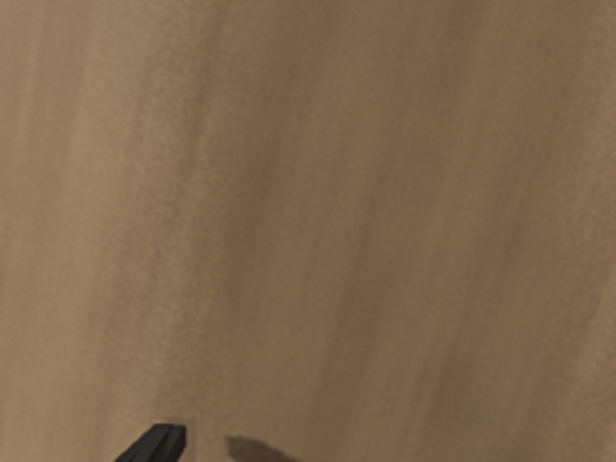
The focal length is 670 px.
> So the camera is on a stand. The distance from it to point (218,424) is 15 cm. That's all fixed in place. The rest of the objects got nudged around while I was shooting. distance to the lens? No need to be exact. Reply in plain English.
15 cm, as you mentioned.
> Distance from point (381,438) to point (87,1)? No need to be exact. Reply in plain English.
I get 10 cm.
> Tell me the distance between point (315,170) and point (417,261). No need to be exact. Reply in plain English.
I get 3 cm.
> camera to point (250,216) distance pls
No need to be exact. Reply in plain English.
That's 13 cm.
